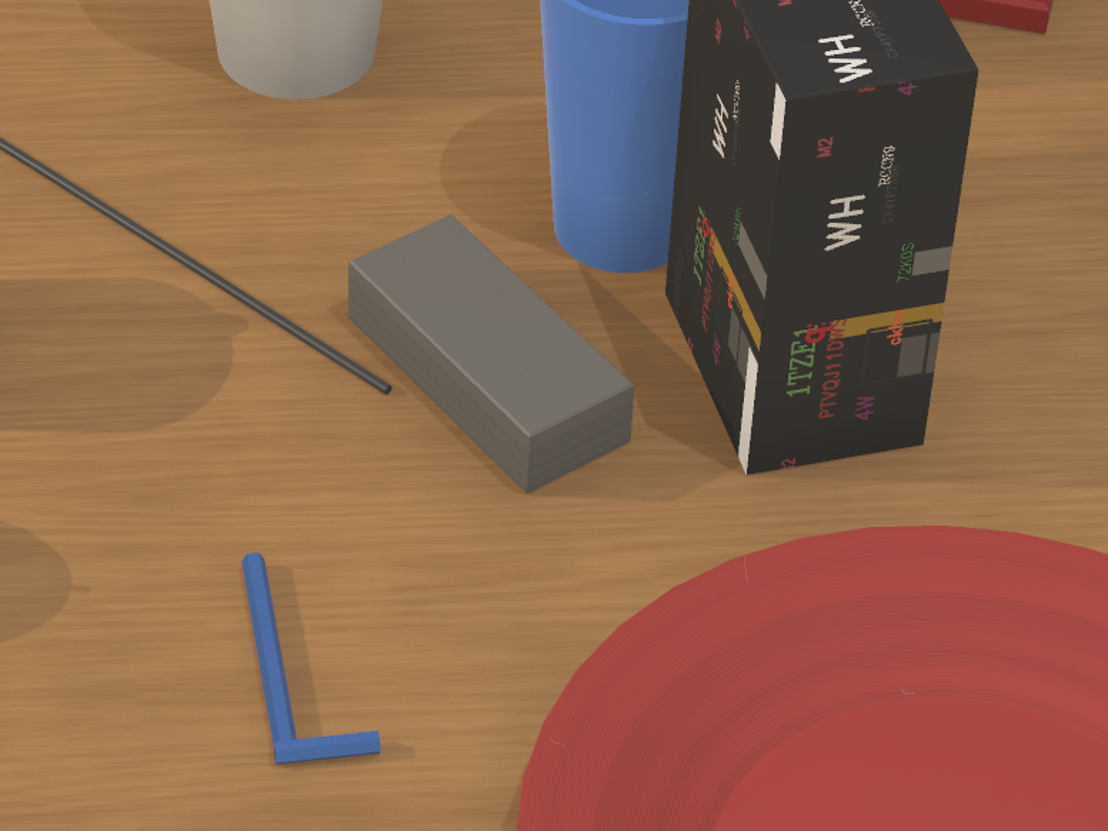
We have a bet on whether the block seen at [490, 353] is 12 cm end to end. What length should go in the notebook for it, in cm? 10
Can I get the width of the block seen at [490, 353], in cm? 5
